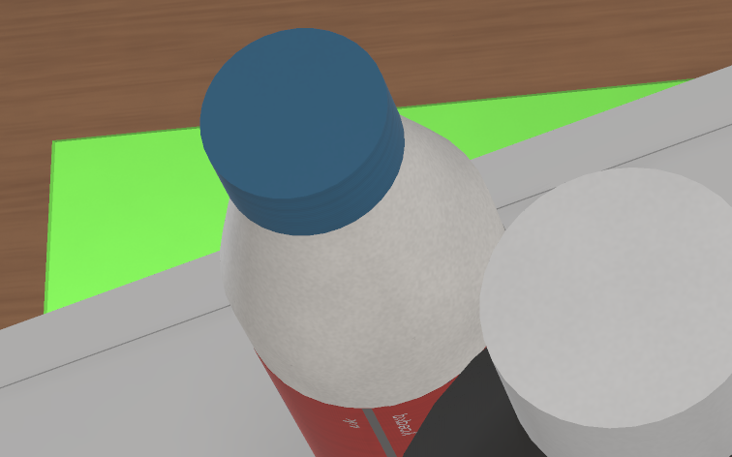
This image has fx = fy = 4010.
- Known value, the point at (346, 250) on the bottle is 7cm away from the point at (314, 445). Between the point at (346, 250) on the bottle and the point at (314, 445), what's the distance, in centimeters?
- 7 cm
